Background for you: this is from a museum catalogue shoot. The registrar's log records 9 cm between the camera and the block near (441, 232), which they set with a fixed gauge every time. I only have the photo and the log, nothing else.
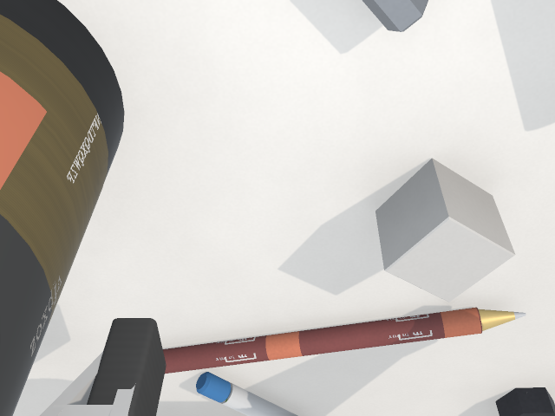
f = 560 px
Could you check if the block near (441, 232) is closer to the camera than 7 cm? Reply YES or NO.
NO.
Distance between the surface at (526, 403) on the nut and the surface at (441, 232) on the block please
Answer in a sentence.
The 3D distance between the surface at (526, 403) on the nut and the surface at (441, 232) on the block comes to 9 cm.
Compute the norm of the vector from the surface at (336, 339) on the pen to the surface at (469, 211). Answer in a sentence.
Between the surface at (336, 339) on the pen and the surface at (469, 211), the distance is 5 cm.
